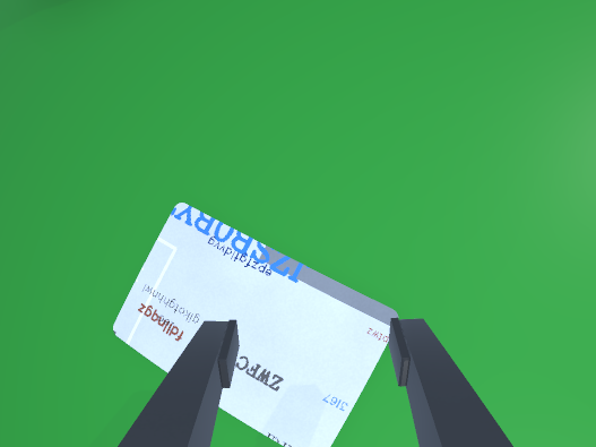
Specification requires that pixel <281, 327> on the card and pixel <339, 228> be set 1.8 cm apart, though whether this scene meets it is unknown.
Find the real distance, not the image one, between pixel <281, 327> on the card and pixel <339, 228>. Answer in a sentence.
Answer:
I'd say 3.7 cm.
